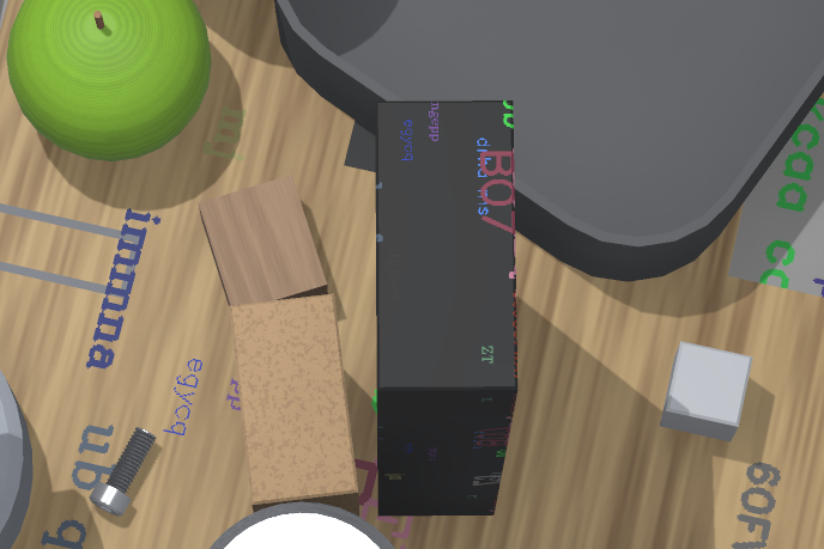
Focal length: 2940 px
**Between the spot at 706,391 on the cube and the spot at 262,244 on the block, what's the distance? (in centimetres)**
15.3

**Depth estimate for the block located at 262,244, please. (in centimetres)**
96.5

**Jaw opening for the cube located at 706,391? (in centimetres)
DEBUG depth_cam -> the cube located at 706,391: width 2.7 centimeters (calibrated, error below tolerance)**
2.7

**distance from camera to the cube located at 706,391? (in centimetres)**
103.7

